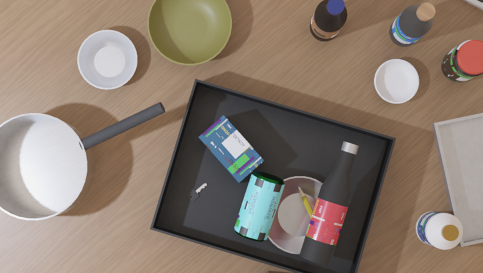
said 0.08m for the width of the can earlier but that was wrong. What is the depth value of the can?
Approximately 1.75m

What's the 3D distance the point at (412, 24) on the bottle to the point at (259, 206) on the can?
Approximately 0.44m

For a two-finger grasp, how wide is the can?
Approximately 0.06m

